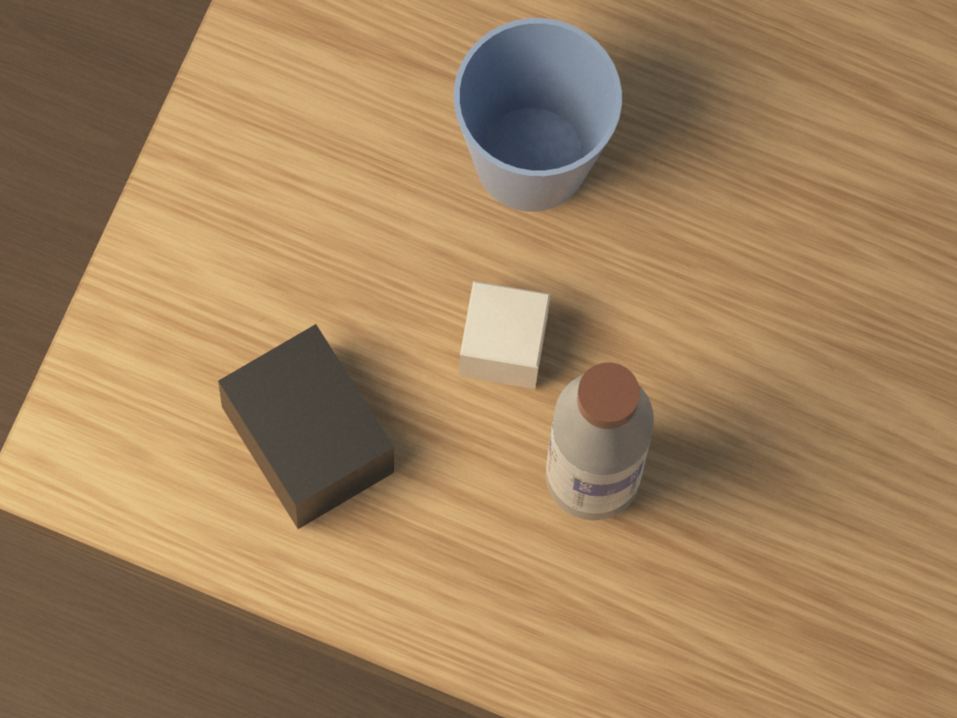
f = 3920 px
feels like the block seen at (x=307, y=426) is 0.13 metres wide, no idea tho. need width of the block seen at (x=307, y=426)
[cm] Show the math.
Distance ~ 200.9 cm
Edges: (254, 459), (359, 393)
Apparent span = sqrt((359 - 254)**2 + (459 - 393)**2) = 124 px
Real span = distance * apparent span / focal length = 200.9 * 124 / 3920 = 6.4 cm
